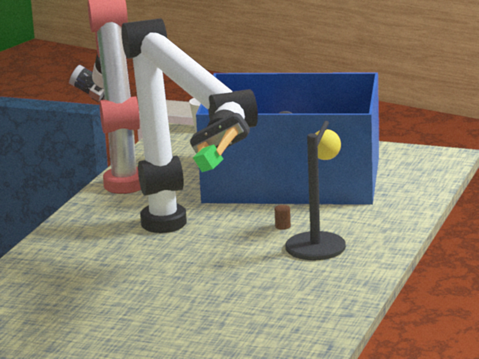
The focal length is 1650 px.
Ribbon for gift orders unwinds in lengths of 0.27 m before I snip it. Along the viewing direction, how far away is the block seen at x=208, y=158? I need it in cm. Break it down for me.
Real size ≈ 4.5 cm
Endpoints: (198, 164), (216, 152)
Size in pixels = sqrt((216 - 198)^2 + (164 - 152)^2) = 22 px
Distance = focal length * real size / size in pixels = 1650 * 4.5 / 22 = 337.5 cm
